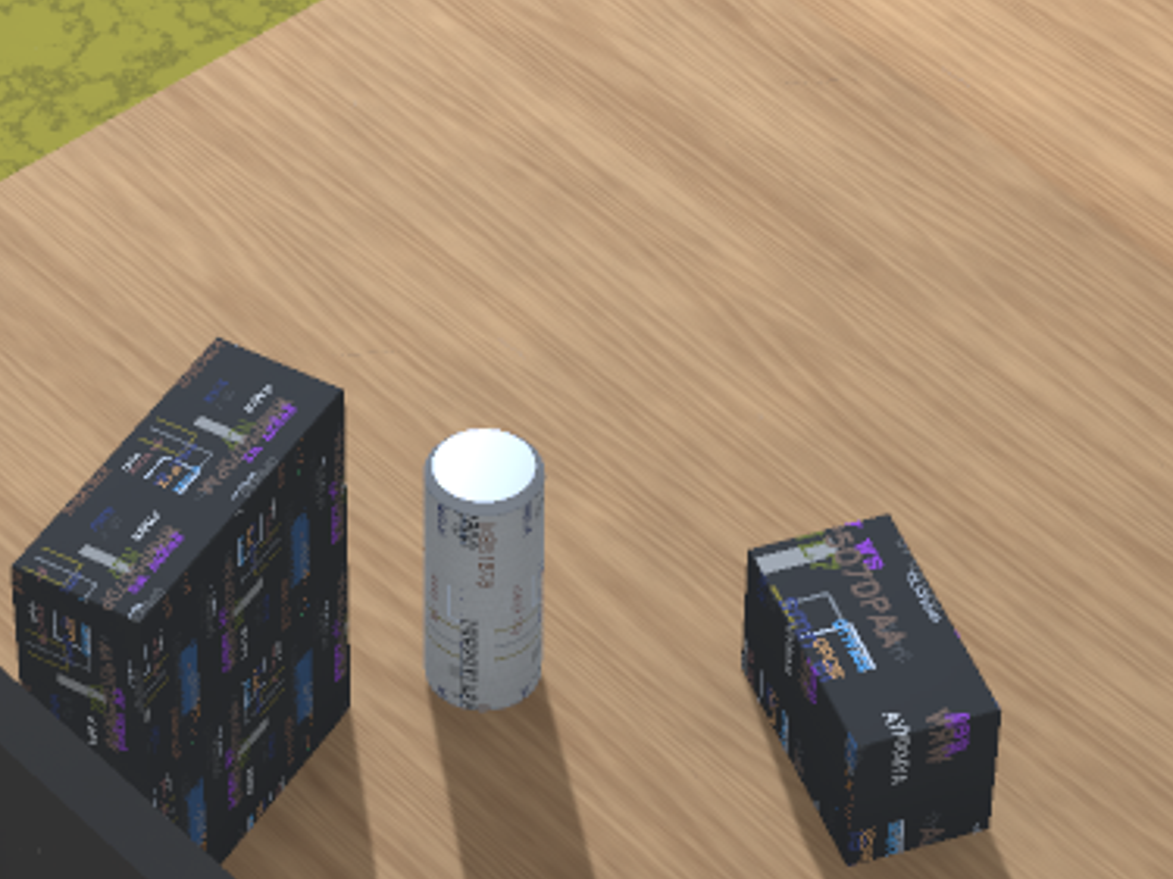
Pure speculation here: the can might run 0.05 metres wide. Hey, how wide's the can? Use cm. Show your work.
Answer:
Distance ≈ 246.1 cm
Edges: (423, 569), (542, 569)
Span in the image = 542 − 423 = 119 px
Focal length ≈ 5600 px
Real span = distance × span in the image ÷ focal length = 246.1 × 119 ÷ 5600 = 5.2 cm
